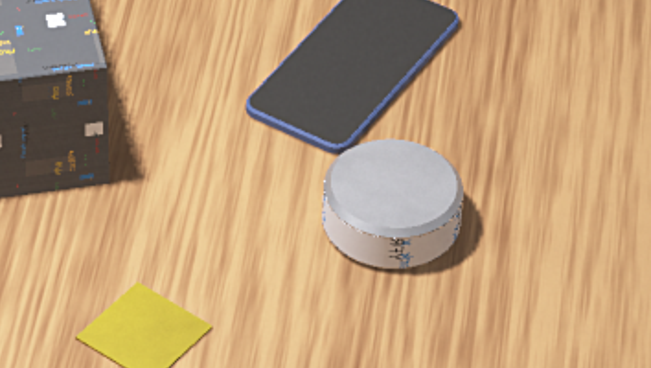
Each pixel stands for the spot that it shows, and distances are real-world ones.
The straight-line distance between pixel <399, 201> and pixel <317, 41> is 0.18 m.
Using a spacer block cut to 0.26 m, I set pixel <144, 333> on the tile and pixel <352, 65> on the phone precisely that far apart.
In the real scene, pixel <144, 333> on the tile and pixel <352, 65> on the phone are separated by 0.26 m, point to point.
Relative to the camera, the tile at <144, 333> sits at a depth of 1.68 m.
